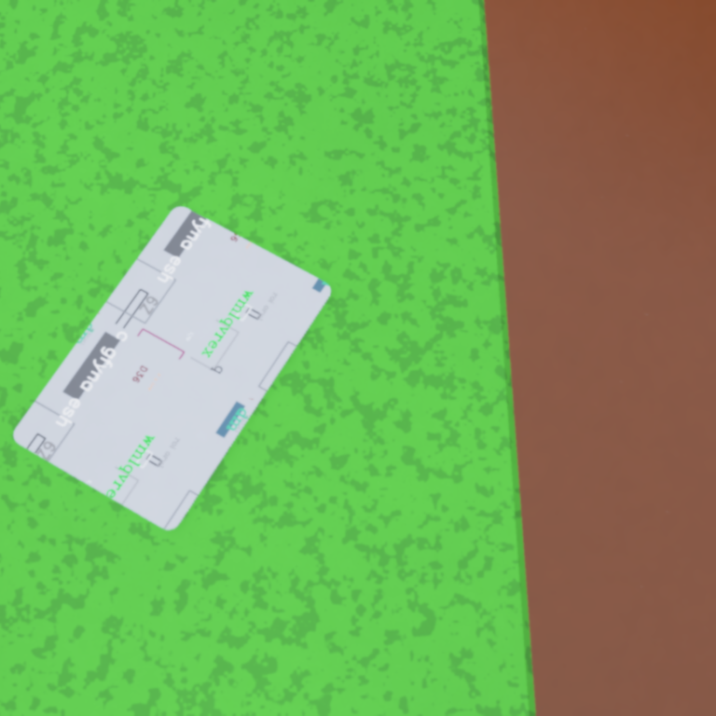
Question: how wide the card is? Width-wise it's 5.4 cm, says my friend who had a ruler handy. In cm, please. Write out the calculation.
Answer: Actual size ≈ 5.4 cm (as stated)
No estimate is needed, so the answer is 5.4 cm.
